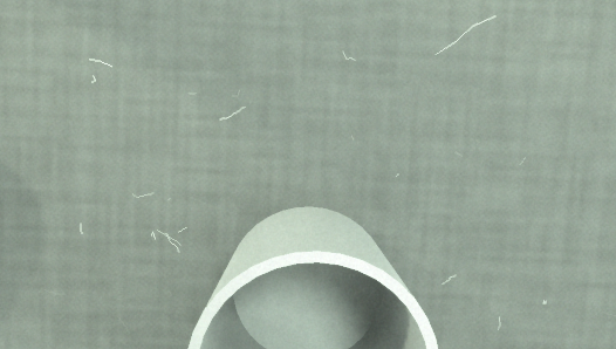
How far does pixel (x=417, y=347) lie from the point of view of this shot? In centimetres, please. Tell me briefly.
Approximately 18.2cm.
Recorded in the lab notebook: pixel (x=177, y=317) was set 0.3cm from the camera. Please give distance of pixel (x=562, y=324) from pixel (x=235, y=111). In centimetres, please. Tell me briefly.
Close to 16.8cm.
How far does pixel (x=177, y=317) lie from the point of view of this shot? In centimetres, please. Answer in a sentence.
That 0.3cm doesn't fit this picture. I'd estimate 26.4cm.
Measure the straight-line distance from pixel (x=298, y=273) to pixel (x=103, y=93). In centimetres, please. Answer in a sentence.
They're about 10.9cm apart.
